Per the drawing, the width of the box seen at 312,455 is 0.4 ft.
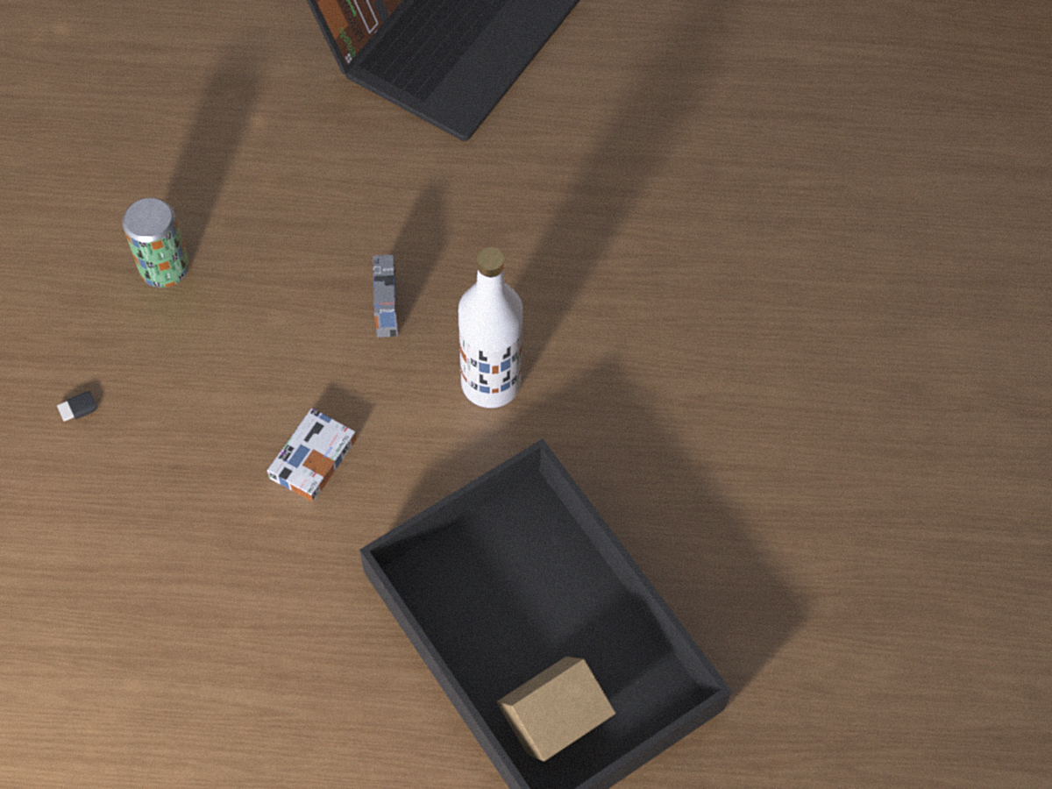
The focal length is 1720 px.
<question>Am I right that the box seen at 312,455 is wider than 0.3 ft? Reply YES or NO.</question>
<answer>YES</answer>
